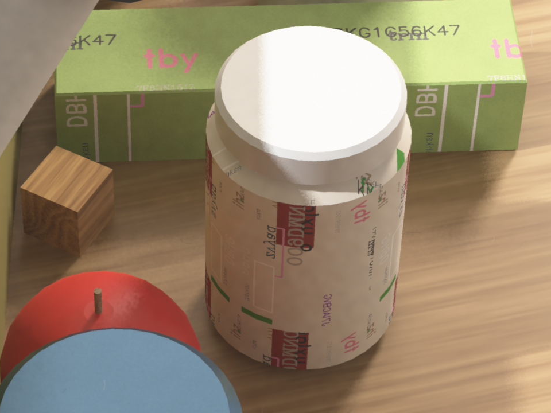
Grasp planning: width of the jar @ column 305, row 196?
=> 6.7 cm
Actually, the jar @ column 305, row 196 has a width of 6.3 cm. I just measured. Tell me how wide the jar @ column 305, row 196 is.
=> 6.3 cm
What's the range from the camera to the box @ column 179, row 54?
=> 81.4 cm
